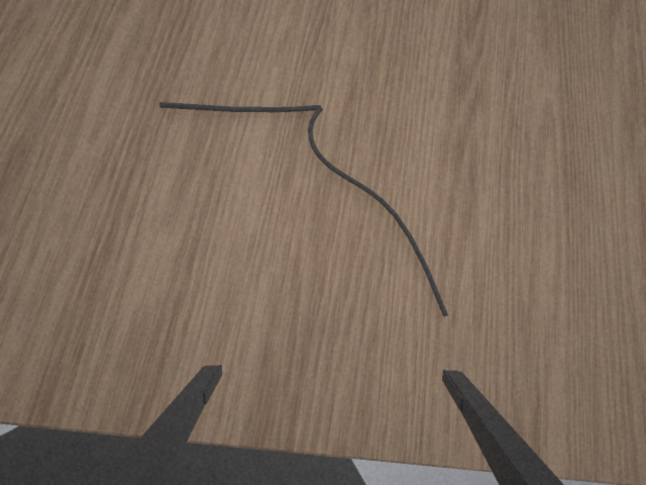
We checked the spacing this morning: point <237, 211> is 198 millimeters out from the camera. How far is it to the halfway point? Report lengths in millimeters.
99 millimeters.
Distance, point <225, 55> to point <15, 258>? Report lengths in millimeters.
Around 187 millimeters.
